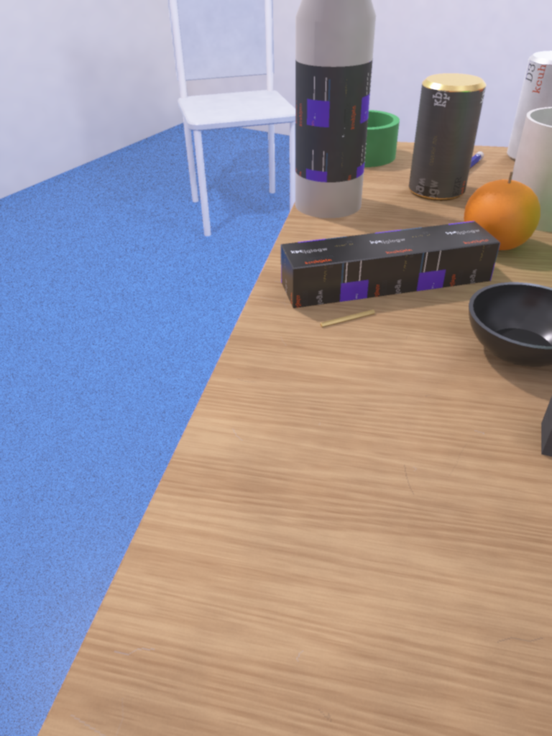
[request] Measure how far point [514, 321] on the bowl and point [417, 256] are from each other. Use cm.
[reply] 9.4 cm.
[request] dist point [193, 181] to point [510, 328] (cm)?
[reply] 241.8 cm.
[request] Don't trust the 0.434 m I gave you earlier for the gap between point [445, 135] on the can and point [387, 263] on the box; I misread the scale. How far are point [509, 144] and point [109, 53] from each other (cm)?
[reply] 297.2 cm.
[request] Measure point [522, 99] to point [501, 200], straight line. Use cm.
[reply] 29 cm.
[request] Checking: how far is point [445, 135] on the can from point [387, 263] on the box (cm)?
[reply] 22.5 cm.
